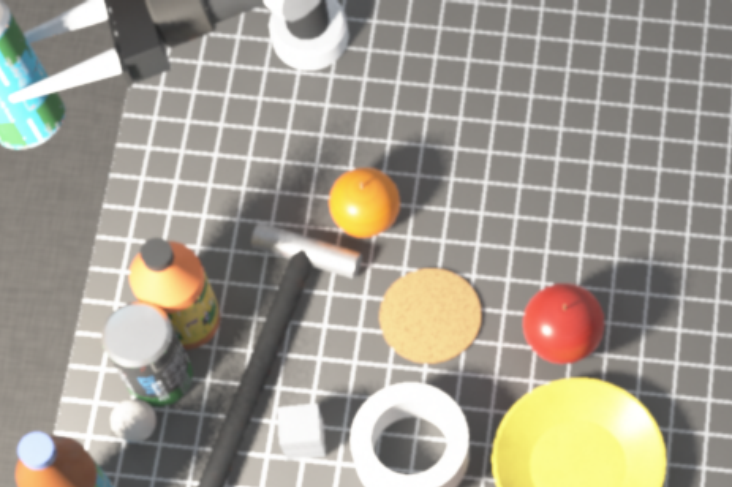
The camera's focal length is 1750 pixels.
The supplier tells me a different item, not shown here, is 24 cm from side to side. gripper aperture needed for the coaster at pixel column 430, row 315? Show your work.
Distance from the camera ≈ 177.9 cm
Endpoints: (380, 316), (479, 316)
Span in pixels = 479 - 380 = 99 px
True span = distance from the camera · span in pixels / focal length = 177.9 · 99 / 1750 = 10.1 cm
